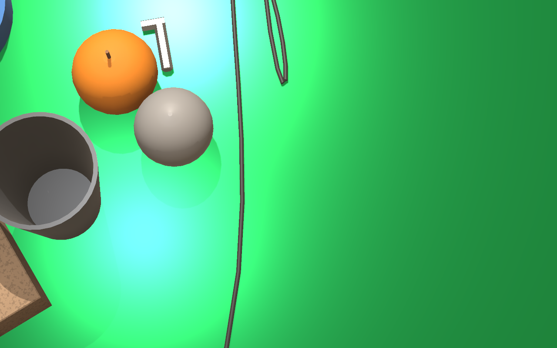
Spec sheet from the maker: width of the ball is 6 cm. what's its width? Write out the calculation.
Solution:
Real span ~ 6.0 cm (your figure)
Answer: 6.0 cm
